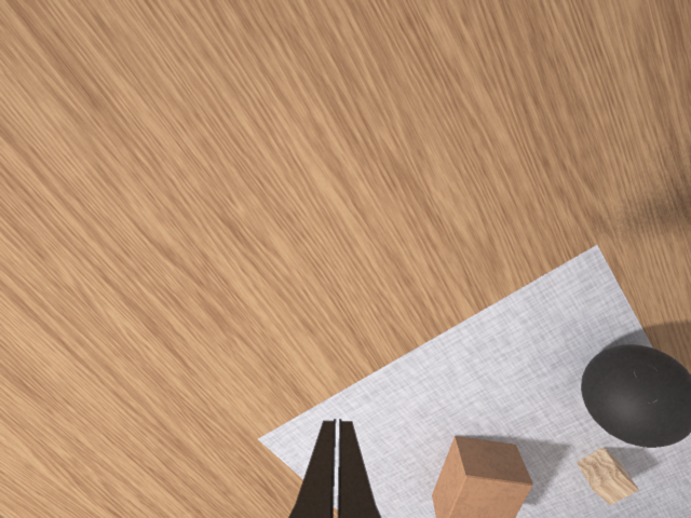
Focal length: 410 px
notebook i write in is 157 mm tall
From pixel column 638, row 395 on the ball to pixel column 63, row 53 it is 336 mm.
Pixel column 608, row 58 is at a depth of 192 mm.
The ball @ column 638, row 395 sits 215 mm from the camera.
